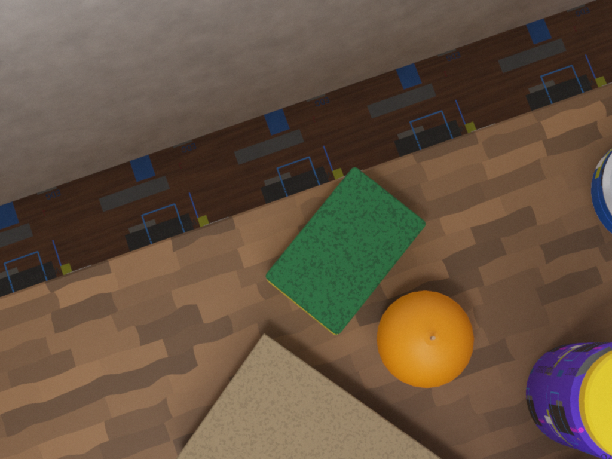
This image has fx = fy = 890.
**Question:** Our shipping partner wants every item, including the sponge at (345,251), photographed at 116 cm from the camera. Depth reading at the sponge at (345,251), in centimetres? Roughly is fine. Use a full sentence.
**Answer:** The depth at the sponge at (345,251) is 65 cm.

